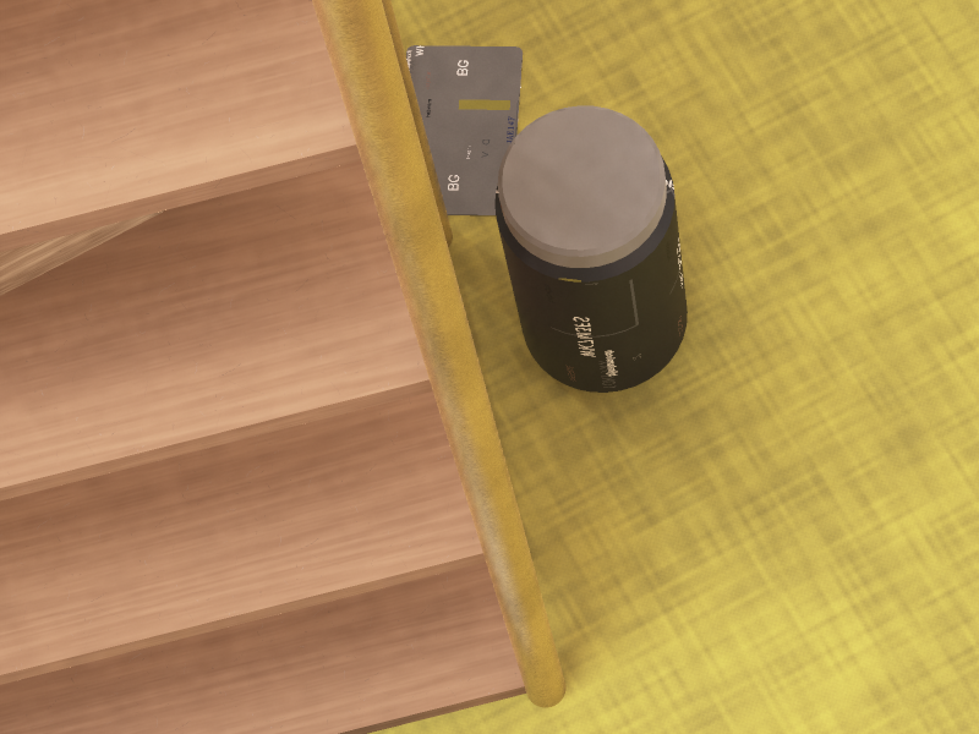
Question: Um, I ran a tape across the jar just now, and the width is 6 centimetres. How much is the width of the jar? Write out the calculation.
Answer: Physical span = 6.0 cm (given)
So the width is 6.0 cm.
